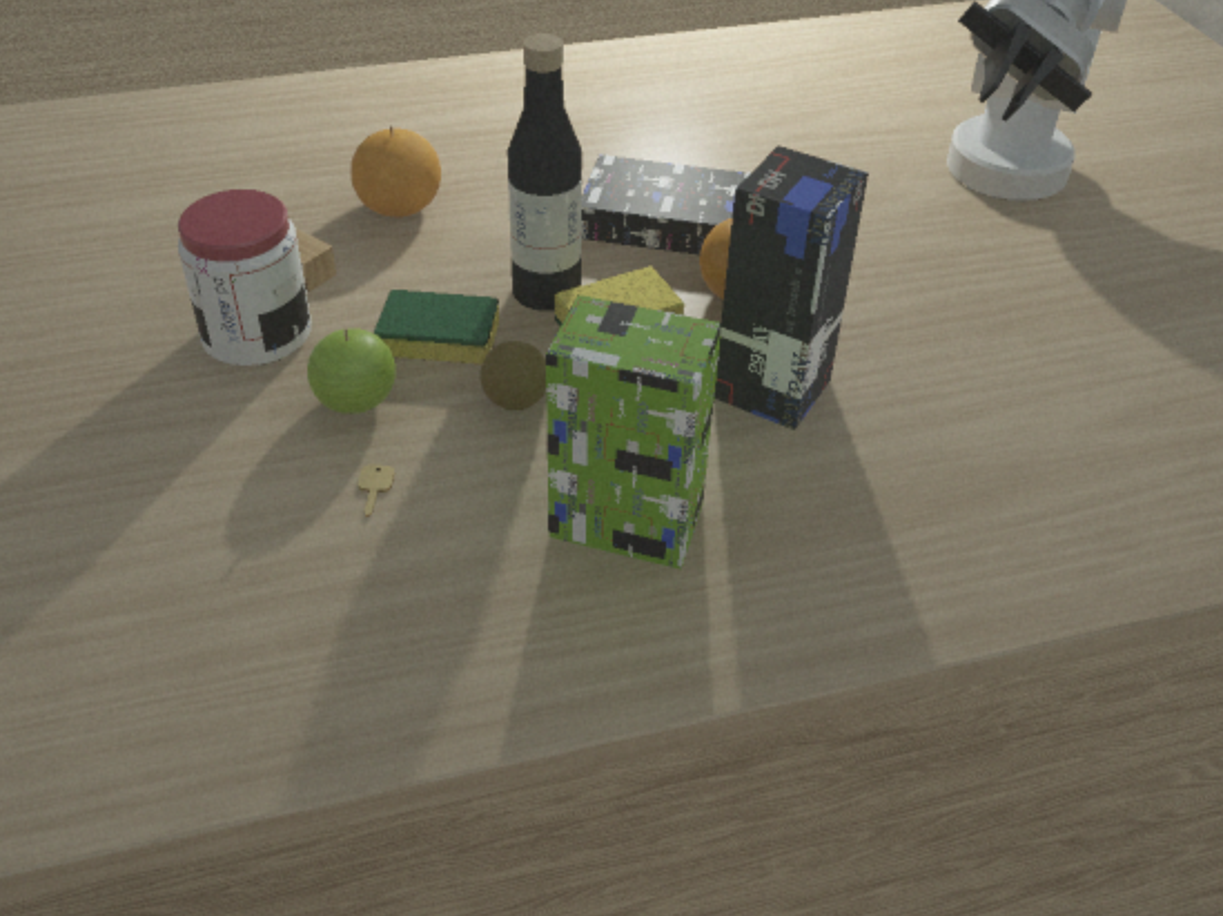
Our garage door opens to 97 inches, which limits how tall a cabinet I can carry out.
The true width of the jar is 3.3 inches.
